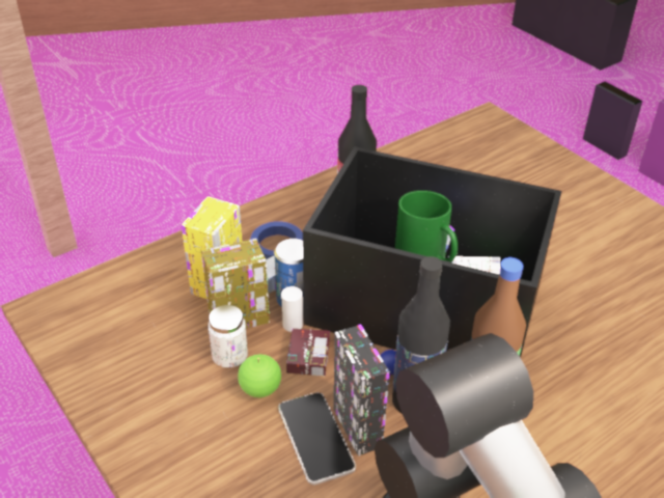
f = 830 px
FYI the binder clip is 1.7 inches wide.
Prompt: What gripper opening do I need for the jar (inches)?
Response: 2.3 inches

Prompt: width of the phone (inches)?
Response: 3 inches

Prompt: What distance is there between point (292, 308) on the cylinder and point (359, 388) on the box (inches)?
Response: 11.5 inches

